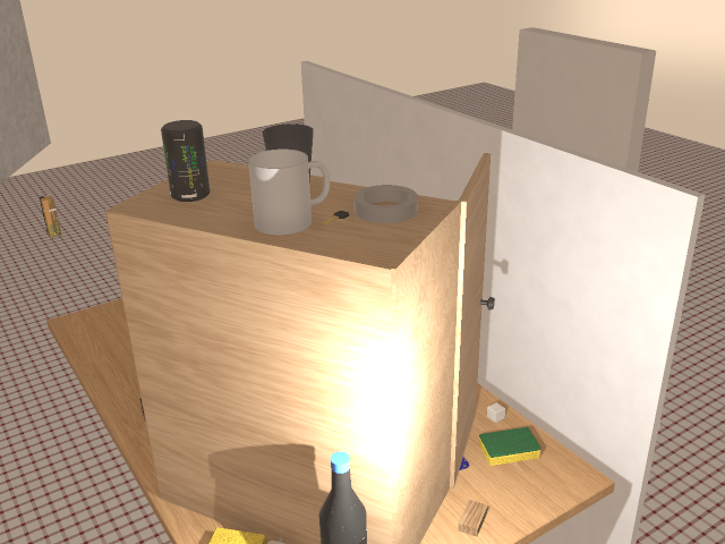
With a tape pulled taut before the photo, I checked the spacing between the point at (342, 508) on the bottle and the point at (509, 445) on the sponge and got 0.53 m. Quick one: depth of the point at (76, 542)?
~2.376 m
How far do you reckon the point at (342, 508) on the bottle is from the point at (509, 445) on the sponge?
0.53 m
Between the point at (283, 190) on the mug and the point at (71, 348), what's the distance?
~1.165 m
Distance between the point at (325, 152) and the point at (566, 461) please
~1.19 m
